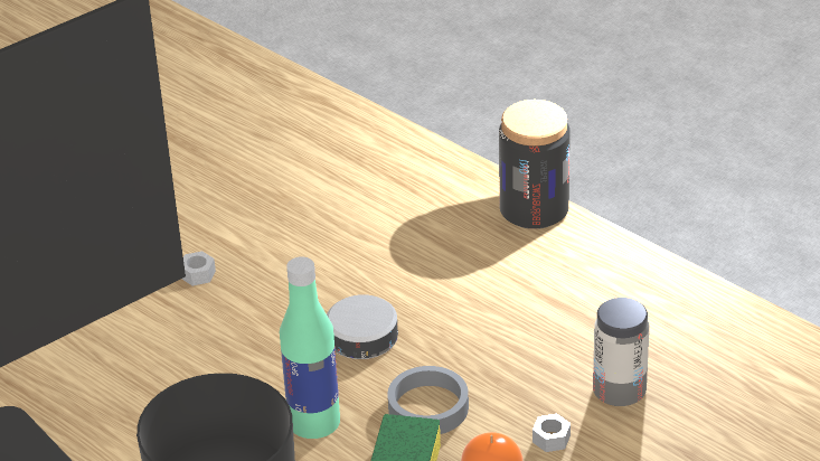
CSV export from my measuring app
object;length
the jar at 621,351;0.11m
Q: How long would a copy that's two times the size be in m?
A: 0.22m.
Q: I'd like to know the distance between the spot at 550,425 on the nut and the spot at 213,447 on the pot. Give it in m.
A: 0.33m.
